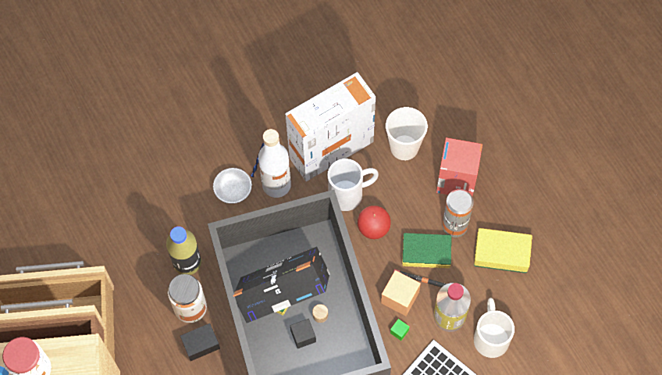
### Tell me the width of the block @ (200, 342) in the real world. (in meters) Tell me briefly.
Roughly 0.06 m.

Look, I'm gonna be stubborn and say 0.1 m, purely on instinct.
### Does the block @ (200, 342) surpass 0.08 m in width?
no

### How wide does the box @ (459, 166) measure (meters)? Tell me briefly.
I'd estimate 0.07 m.

